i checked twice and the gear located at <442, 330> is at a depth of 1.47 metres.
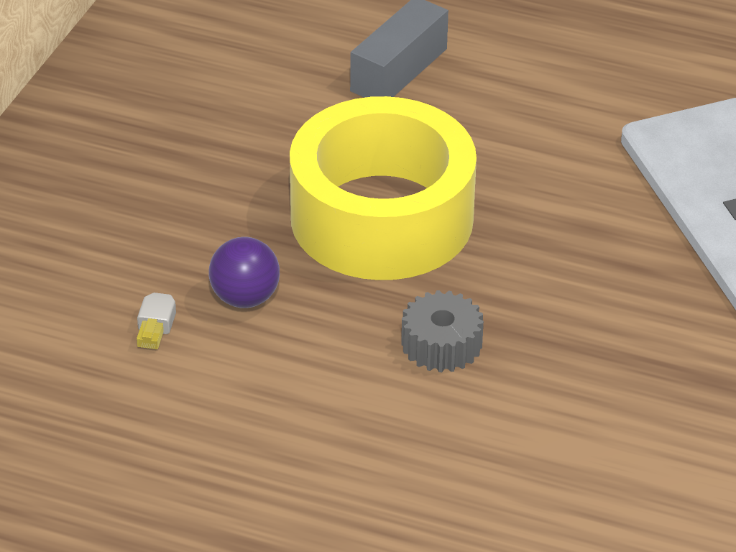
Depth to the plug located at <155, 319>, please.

about 1.49 metres

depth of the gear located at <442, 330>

1.47 metres

